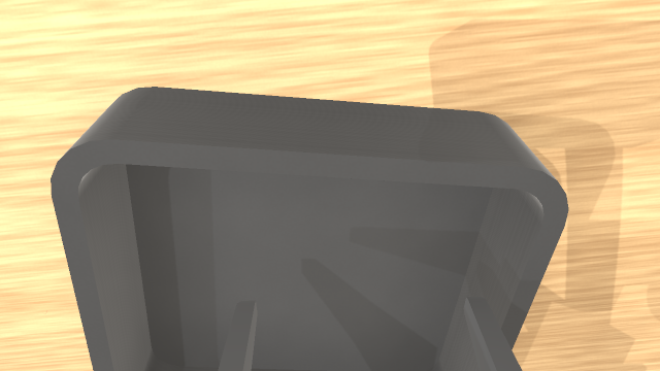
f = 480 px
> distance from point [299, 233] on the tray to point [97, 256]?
It comes to 6.6 centimetres.
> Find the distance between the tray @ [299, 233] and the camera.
I'd say 17.3 centimetres.
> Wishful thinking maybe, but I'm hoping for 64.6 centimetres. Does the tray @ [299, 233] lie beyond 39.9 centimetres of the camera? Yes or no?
No.
